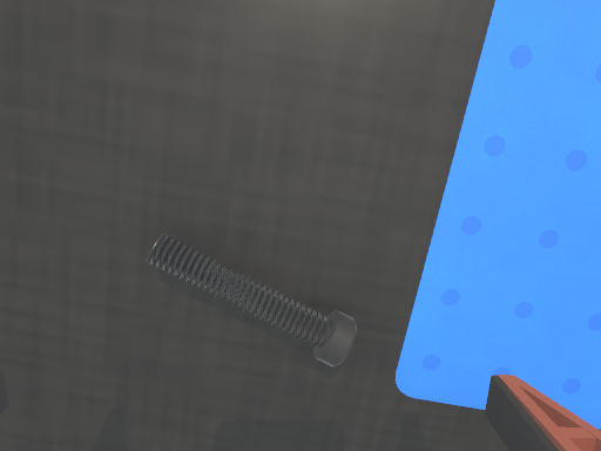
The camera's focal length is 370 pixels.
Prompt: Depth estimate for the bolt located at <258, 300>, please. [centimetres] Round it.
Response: 13 cm

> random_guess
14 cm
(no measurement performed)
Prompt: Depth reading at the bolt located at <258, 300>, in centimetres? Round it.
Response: 13 cm

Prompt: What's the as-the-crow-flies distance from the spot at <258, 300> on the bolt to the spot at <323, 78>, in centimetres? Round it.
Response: 8 cm

